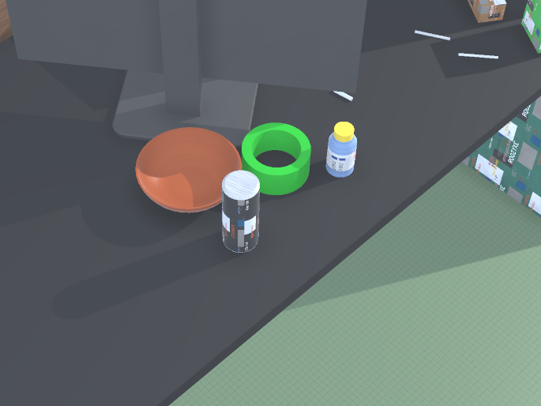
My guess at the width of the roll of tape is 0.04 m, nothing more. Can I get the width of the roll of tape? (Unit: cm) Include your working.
Distance from the camera ≈ 168.1 cm
Edge pixels: (242, 158), (309, 158)
Size in pixels = 309 − 242 = 67 px
Focal length ≈ 1110 px
Physical size = distance from the camera × size in pixels / focal length = 168.1 × 67 / 1110 = 10.1 cm
